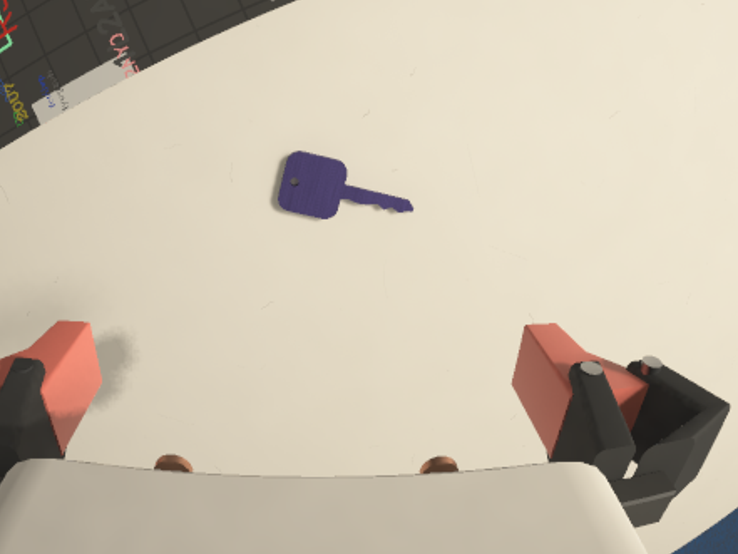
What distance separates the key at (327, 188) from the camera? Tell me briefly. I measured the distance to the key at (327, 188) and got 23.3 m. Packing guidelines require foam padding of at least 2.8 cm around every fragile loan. Roughly 23.3 cm. The 23.3 m figure must have the wrong number or unit.
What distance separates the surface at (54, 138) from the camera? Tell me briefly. It's 20.6 cm away.
